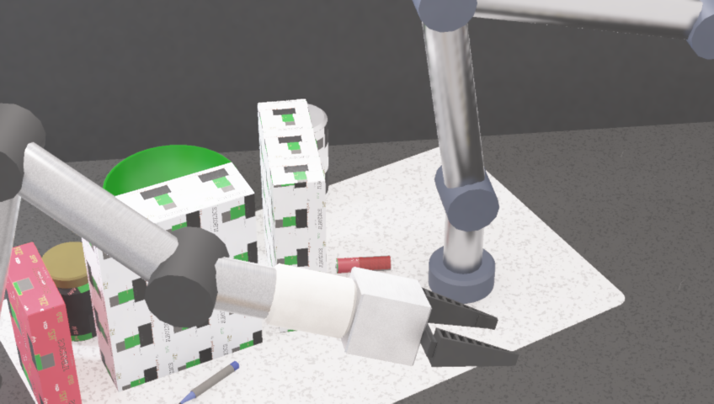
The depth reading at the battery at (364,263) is 1.66 metres.
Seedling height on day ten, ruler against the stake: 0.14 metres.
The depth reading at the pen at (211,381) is 1.51 metres.
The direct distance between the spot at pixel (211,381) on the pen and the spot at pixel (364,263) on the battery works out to 0.25 metres.
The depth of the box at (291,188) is 1.46 metres.
